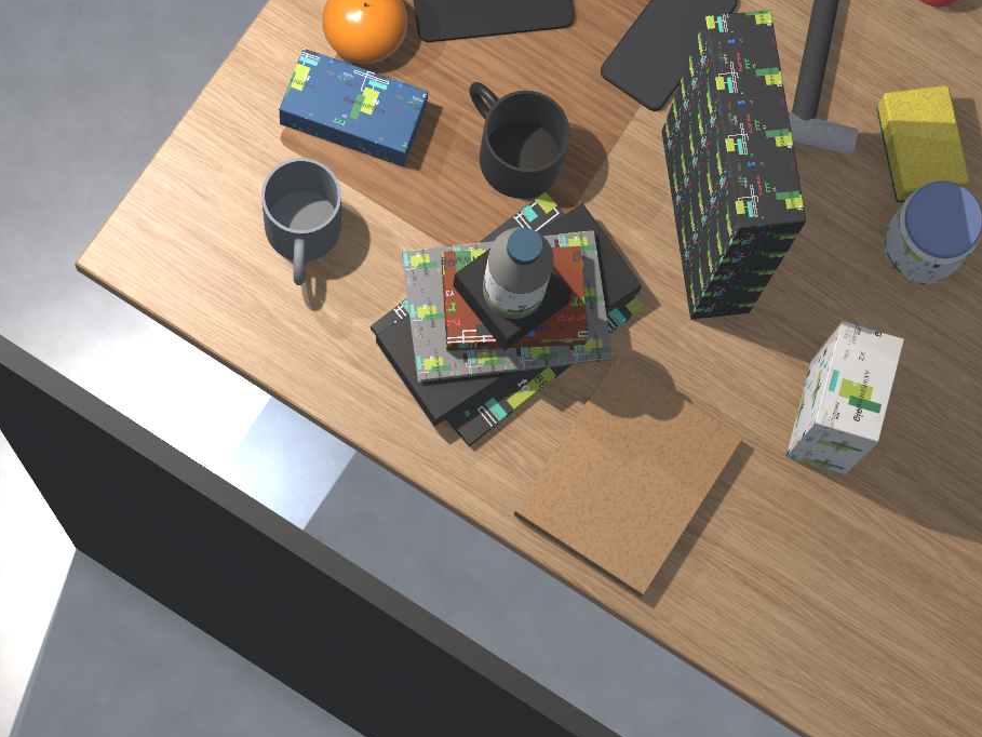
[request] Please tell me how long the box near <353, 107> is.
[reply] 0.4 ft
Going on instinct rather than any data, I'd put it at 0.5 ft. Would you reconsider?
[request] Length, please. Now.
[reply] 0.4 ft
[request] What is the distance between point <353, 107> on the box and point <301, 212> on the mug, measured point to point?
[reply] 0.4 ft
